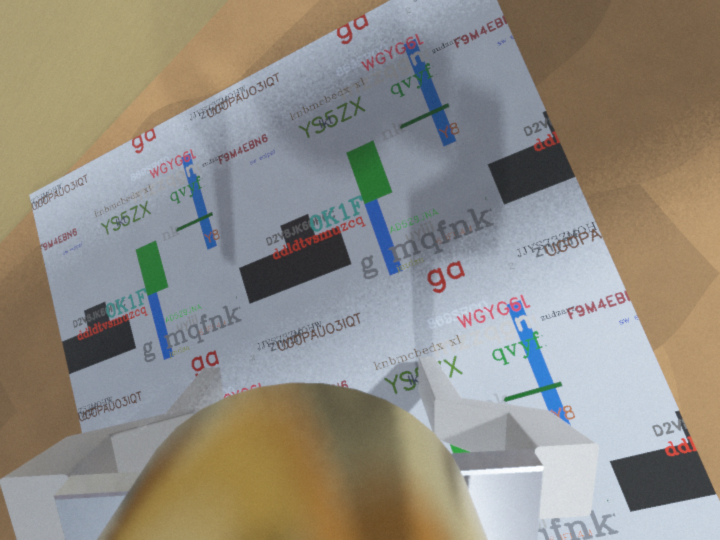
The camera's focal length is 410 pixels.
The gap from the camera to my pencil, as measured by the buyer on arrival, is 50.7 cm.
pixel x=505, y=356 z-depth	12.9 cm
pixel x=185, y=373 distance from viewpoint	16 cm
